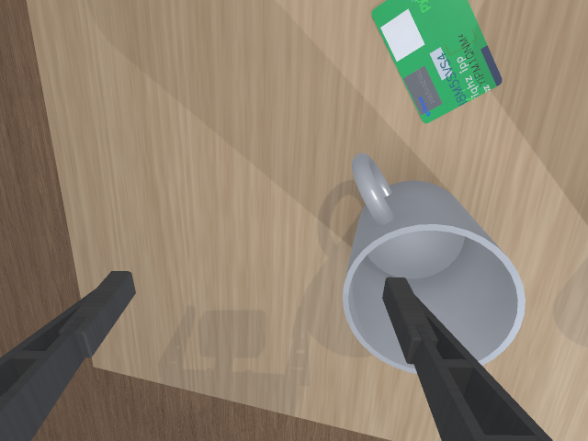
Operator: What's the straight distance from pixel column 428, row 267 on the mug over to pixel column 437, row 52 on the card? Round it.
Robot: 16 cm.
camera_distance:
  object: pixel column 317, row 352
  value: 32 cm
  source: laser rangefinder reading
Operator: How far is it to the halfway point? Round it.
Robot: 16 cm.
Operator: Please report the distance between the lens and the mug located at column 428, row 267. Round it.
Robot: 27 cm.
